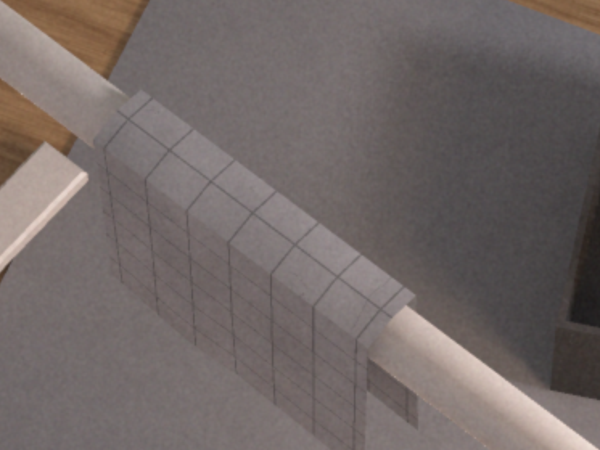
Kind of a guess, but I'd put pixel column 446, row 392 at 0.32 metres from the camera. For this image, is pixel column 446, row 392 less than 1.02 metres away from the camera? No.
